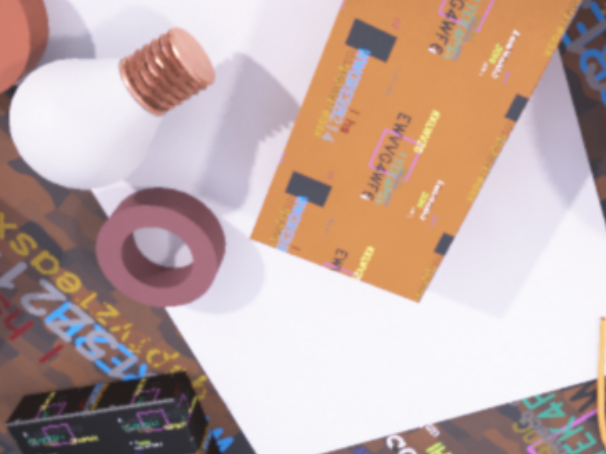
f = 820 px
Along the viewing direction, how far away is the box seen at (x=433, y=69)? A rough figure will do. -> 31 cm.
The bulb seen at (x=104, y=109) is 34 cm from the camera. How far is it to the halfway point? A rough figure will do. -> 17 cm.
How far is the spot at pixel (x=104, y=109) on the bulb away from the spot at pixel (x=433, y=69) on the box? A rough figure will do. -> 13 cm.
